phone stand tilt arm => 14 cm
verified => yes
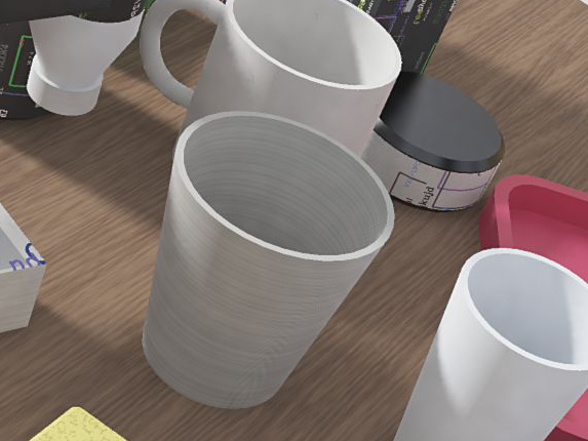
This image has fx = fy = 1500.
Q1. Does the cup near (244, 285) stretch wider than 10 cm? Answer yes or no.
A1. no

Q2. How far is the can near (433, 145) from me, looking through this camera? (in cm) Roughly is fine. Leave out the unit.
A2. 78

